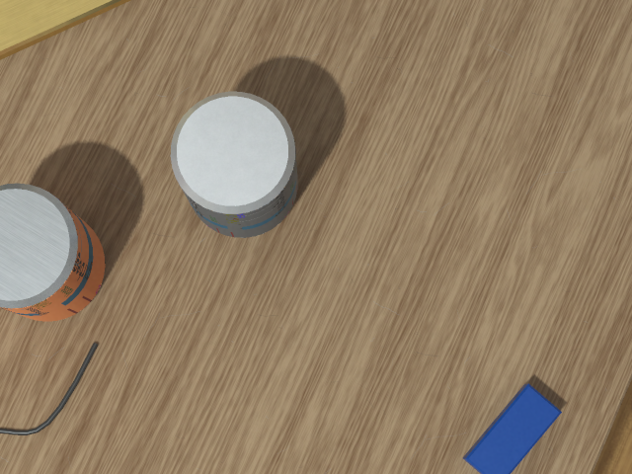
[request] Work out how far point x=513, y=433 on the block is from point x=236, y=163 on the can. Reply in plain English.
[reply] Roughly 25.1cm.
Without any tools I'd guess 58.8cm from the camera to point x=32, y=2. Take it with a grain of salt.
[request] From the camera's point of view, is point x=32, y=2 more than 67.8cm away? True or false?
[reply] True
